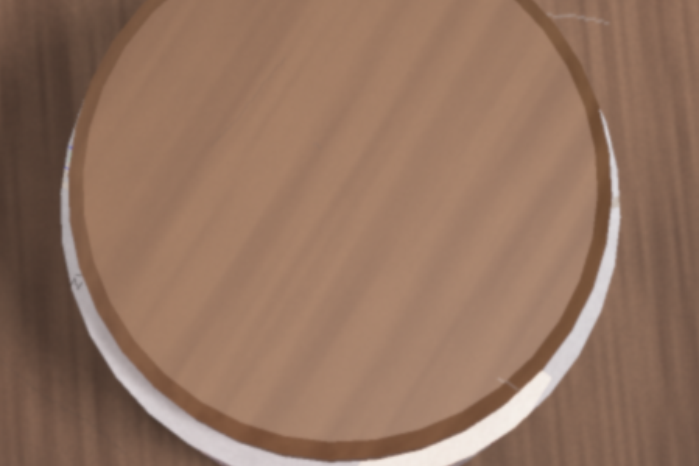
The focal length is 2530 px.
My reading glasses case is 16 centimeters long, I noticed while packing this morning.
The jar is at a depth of 30 centimeters.
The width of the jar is 7 centimeters.
